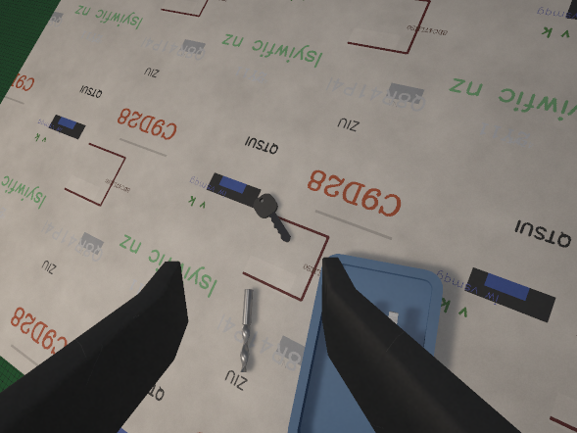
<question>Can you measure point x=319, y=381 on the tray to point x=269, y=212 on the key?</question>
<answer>My estimate is 14.2 centimetres.</answer>
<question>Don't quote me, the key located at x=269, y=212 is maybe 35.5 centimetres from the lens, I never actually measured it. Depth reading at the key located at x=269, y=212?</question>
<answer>Depth: 33.9 centimetres.</answer>
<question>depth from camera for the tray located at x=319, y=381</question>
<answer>Approximately 29 centimetres.</answer>
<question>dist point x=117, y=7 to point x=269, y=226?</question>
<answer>Roughly 36 centimetres in a straight line.</answer>
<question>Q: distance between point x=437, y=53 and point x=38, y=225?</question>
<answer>Roughly 43.6 centimetres in a straight line.</answer>
